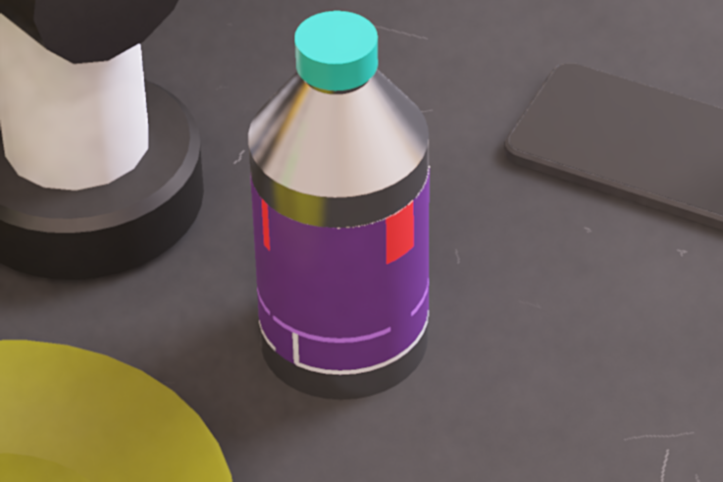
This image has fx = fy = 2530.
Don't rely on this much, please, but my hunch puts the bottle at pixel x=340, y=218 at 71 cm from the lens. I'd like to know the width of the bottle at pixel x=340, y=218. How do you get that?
Distance ≈ 96.3 cm
Opposite edges: (252, 205), (428, 205)
Apparent span = 428 − 252 = 176 px
True span = distance × apparent span / focal length = 96.3 × 176 / 2530 = 6.7 cm
